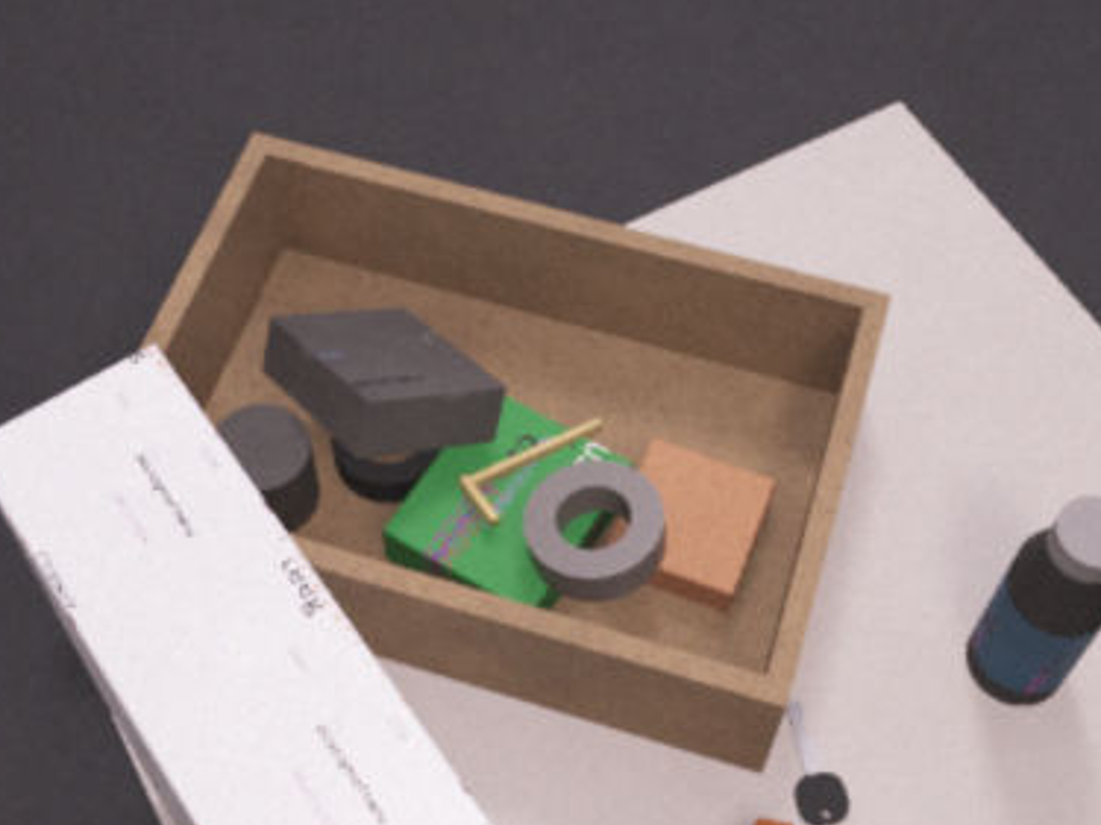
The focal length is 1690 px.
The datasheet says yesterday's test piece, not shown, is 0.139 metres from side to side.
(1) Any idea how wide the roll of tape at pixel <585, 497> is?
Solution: 0.057 metres
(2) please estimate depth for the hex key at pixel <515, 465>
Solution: 0.738 metres
